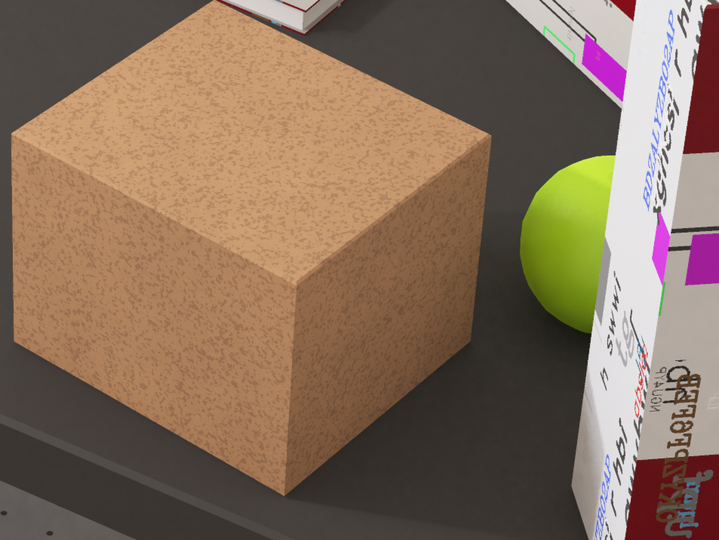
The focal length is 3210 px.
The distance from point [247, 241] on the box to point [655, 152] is 14.5 cm.
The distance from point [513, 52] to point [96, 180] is 27.1 cm.
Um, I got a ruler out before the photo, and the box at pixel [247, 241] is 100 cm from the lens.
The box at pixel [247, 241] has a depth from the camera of 100 cm.
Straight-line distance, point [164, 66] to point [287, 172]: 7 cm.
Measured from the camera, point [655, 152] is 92.2 cm away.
